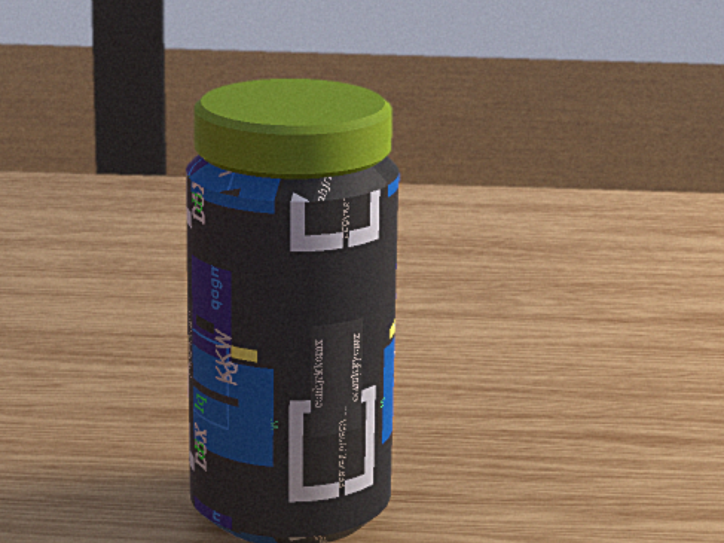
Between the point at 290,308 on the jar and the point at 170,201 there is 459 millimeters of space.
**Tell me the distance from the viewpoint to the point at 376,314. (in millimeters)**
732

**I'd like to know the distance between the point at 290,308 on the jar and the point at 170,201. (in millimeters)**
459

